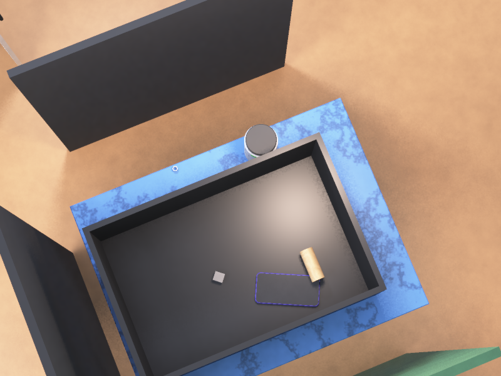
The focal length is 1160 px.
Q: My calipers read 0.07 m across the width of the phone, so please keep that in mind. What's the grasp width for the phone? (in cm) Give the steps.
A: True span ≈ 7.0 cm (from the question)
There's nothing to calculate: the width is 7.0 cm.
